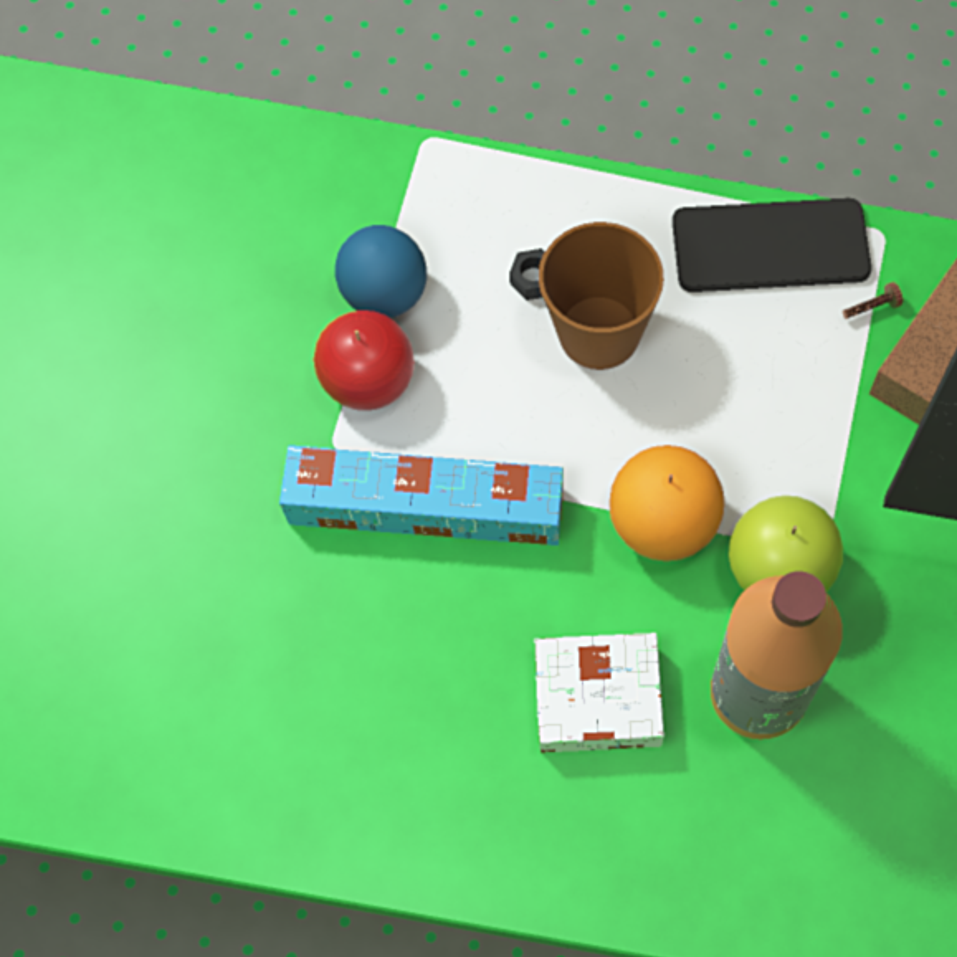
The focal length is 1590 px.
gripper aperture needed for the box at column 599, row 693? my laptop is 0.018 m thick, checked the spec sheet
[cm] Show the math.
Distance ≈ 107.0 cm
Edge pixels: (537, 695), (657, 690)
Size in pixels = √((657 − 537)² + (695 − 690)²) = 120 px
Real size = distance × size in pixels ÷ focal length = 107.0 × 120 ÷ 1590 = 8.1 cm
